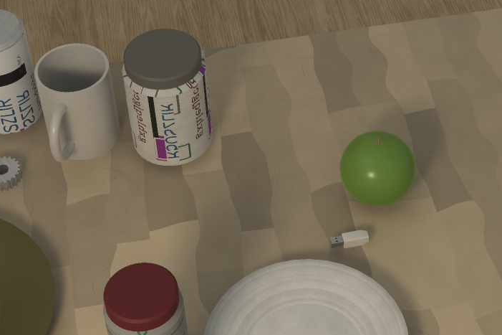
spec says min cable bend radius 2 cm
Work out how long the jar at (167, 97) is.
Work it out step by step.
Distance: about 124.0 cm
Endpoints: (158, 29), (177, 164)
Span in the image = sqrt((177 - 158)^2 + (164 - 29)^2) = 136 px
Focal length: about 1240 px
Physical span = distance * span in the image / focal length = 124.0 * 136 / 1240 = 13.6 cm
